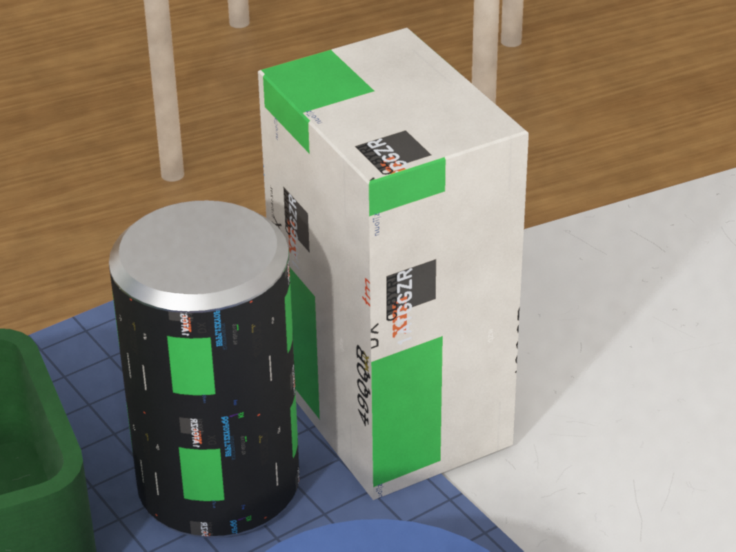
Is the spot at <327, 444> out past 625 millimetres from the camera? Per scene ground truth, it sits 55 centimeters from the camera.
nope
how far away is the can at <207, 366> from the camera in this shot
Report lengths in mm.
475
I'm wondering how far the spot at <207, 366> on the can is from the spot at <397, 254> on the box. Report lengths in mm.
59
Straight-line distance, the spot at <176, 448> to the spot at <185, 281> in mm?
54
